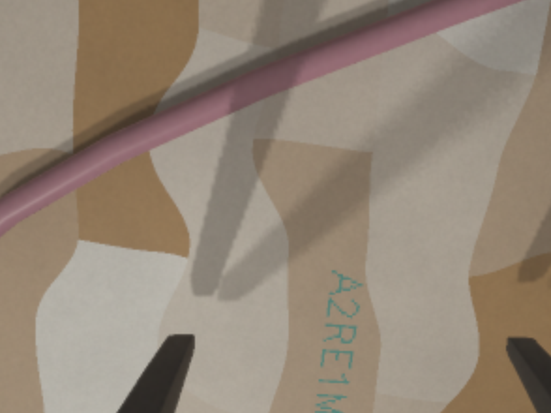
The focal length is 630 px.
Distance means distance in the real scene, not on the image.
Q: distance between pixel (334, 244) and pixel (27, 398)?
approximately 3.4 inches
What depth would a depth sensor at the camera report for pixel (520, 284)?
approximately 5.9 inches
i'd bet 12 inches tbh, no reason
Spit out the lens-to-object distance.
approximately 5.9 inches
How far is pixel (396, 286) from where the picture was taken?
approximately 6 inches
